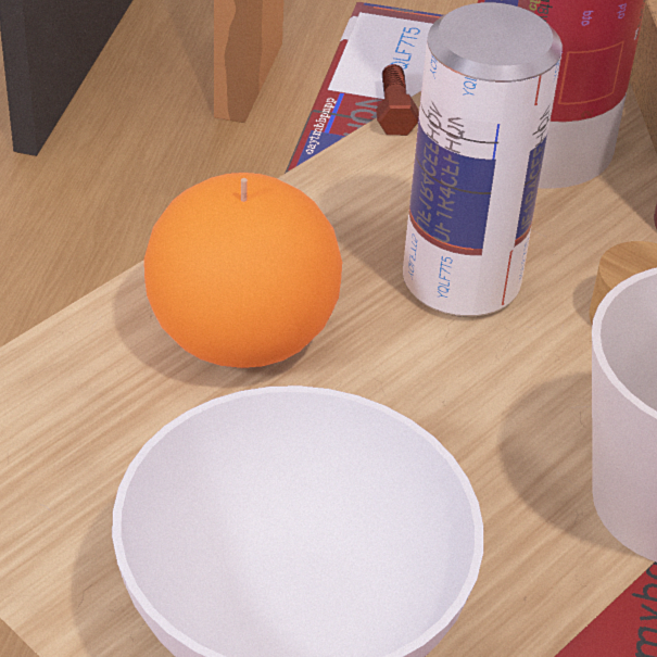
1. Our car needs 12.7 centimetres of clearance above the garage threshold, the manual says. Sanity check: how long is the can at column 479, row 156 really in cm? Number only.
13.9
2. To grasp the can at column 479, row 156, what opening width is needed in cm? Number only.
5.2
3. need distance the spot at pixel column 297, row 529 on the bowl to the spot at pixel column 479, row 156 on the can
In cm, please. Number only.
16.6
